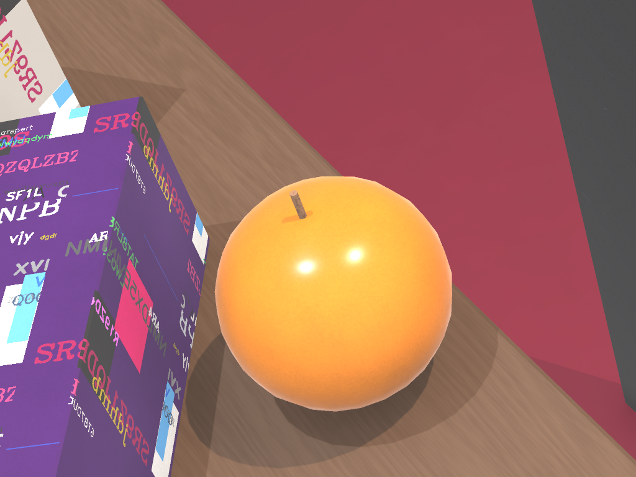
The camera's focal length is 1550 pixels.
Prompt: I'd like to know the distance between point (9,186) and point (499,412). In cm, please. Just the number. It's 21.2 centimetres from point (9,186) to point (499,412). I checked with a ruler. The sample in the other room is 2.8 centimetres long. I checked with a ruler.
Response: 21.2

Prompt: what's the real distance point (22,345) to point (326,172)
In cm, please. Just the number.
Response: 20.1

